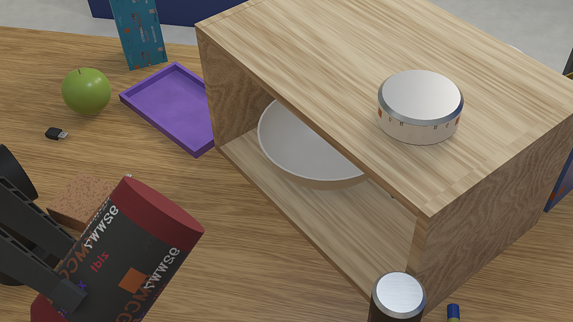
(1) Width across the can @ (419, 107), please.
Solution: 82 millimetres.
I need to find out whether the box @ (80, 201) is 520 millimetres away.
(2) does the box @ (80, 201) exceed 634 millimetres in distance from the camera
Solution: Yes.
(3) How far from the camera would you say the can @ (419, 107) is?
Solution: 568 millimetres.
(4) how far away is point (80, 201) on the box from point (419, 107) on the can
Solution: 484 millimetres.
